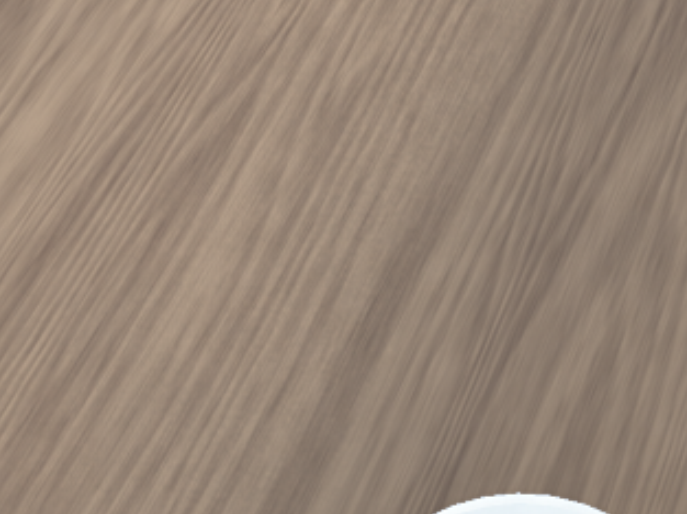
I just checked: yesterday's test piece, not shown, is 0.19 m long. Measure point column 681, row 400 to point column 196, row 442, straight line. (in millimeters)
I'd say 172 millimetres.
